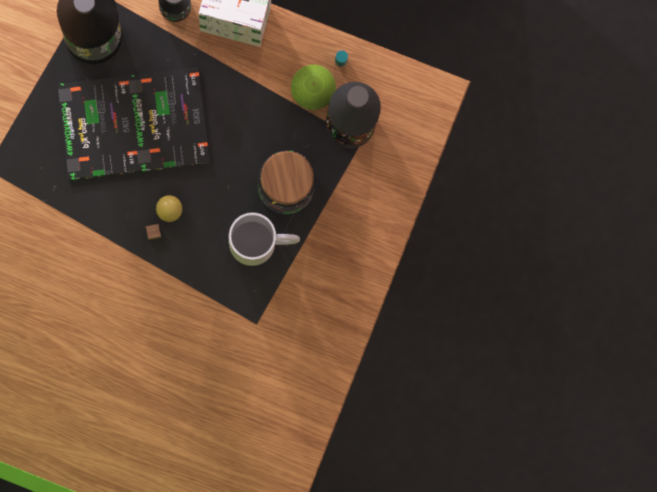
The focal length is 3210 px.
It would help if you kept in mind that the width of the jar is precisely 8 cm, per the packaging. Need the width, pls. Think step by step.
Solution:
Real size = 8.0 cm, as given
No estimate is needed, so the answer is 8.0 cm.
